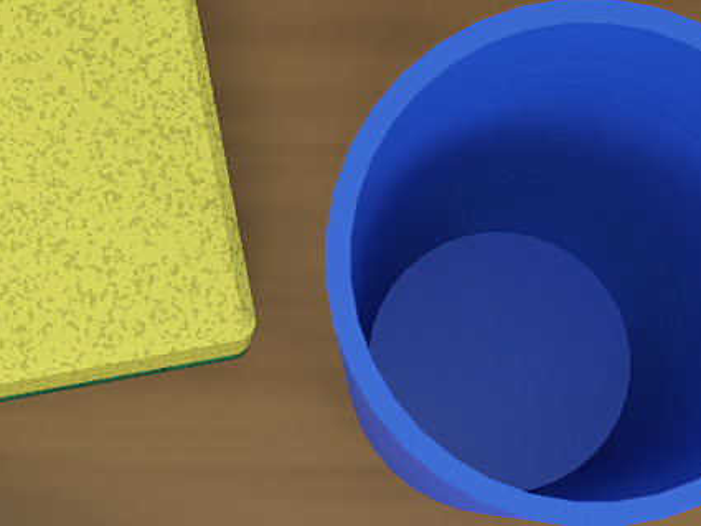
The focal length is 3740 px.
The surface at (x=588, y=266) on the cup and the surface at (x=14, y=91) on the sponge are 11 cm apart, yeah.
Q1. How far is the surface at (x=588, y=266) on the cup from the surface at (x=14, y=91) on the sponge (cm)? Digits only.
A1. 11

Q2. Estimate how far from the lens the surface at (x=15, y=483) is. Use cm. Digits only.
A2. 67.2

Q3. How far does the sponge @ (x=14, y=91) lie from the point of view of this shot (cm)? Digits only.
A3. 64.9

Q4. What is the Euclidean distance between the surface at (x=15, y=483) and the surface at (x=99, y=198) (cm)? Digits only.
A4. 5.9

